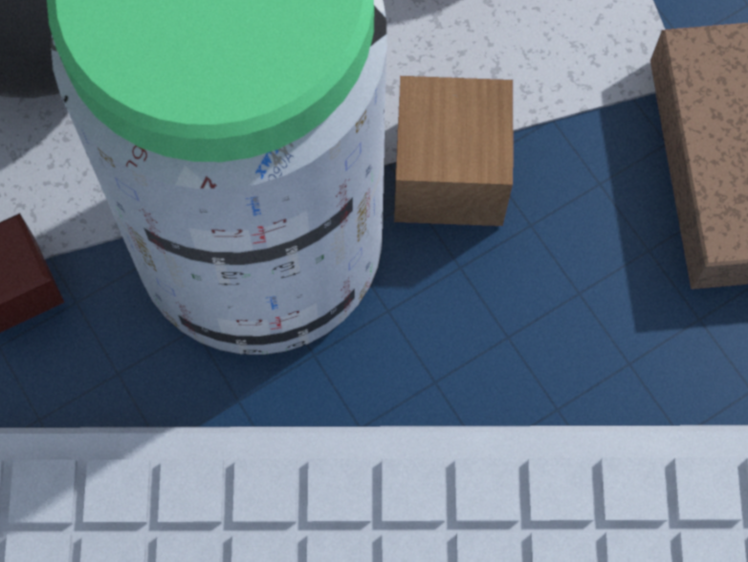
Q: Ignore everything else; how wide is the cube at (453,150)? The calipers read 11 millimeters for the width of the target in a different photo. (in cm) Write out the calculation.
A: Depth ≈ 39.8 cm
Endpoints: (397, 148), (512, 152)
Size in the image = √((512 − 397)² + (152 − 148)²) = 115 px
Focal length ≈ 1480 px
Real size = depth × size in the image / focal length = 39.8 × 115 / 1480 = 3.1 cm
